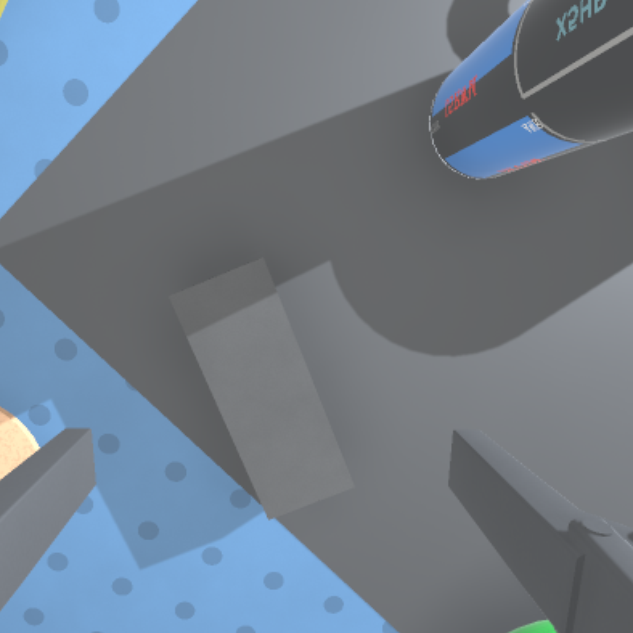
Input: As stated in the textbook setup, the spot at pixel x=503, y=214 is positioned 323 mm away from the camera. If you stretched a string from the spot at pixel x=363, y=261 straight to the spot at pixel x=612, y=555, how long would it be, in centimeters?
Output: About 23.1 centimetres
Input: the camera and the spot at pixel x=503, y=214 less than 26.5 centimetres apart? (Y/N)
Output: N
